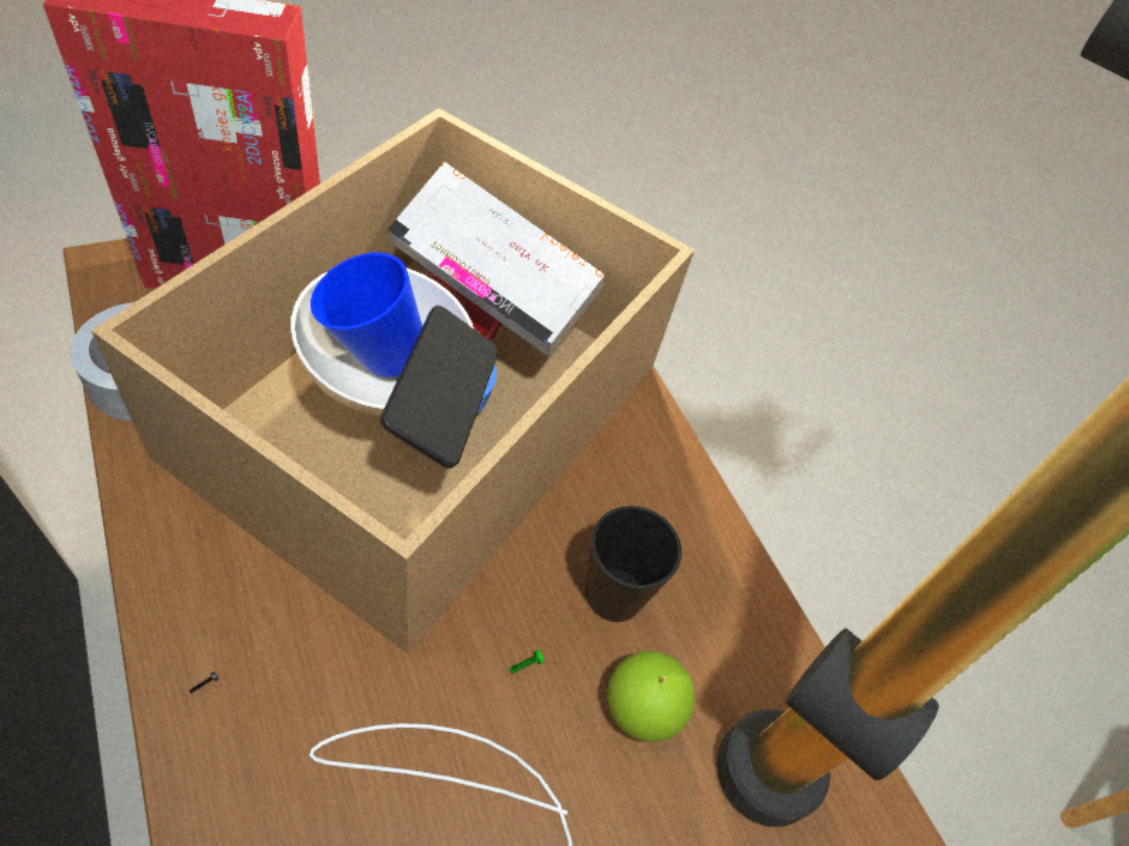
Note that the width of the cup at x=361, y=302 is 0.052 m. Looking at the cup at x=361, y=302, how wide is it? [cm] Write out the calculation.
Actual span = 5.2 cm (your figure)
Answer: 5.2 cm
